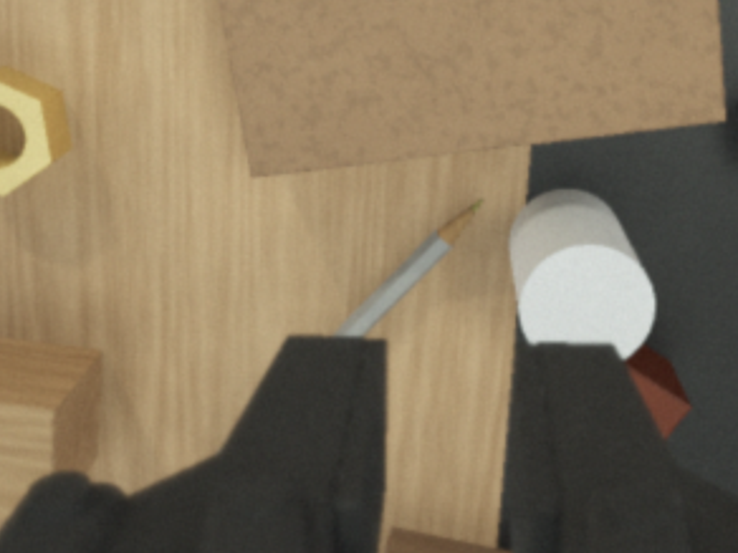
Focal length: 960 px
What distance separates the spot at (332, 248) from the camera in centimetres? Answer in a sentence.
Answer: The spot at (332, 248) is at a depth of 31cm.
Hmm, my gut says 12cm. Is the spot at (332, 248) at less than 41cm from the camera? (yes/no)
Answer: Yes
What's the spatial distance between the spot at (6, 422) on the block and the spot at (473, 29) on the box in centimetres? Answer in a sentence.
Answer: Measured point to point, the spot at (6, 422) on the block and the spot at (473, 29) on the box are 18cm apart.
